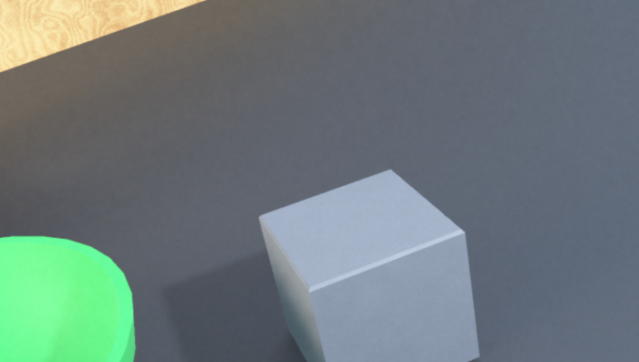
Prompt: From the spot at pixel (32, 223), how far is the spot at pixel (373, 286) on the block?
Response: 7.4 in

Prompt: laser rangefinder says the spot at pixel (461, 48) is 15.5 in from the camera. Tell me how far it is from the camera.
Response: 15.5 in

